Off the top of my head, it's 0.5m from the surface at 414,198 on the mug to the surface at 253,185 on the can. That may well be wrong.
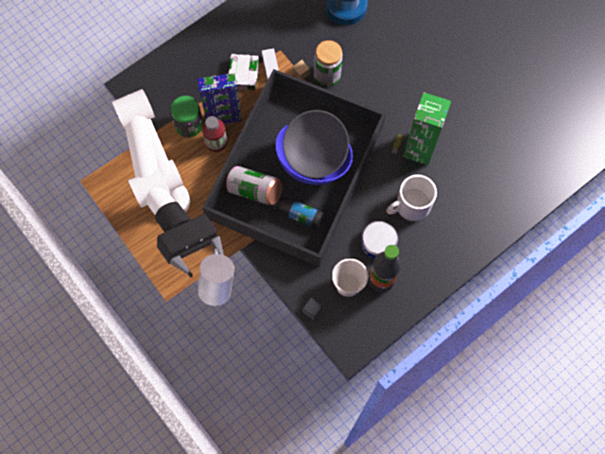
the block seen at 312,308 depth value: 2m
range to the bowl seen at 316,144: 2.1m
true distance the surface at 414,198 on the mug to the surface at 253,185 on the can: 0.4m
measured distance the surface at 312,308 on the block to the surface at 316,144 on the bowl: 0.4m
